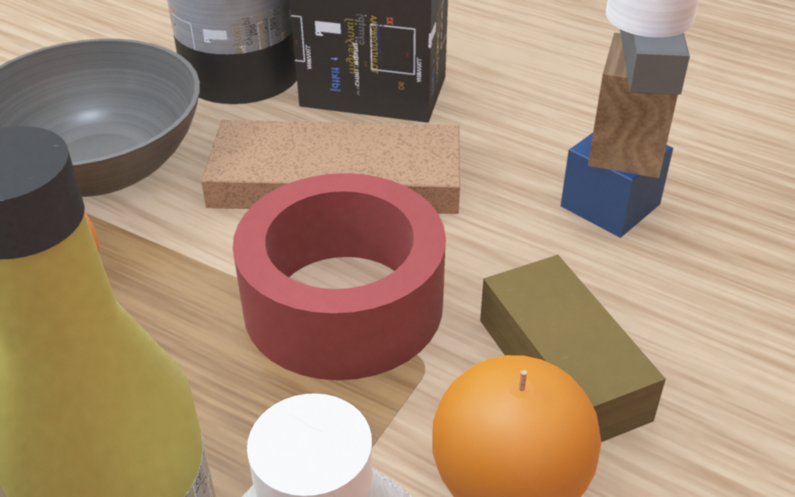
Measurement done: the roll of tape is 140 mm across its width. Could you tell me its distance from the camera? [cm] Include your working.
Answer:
Real size ~ 14.0 cm (your figure)
Endpoints: (237, 276), (444, 276)
Size in the image = 444 - 237 = 207 px
Focal length ~ 930 px
Distance = focal length * real size / size in the image = 930 * 14.0 / 207 = 62.9 cm
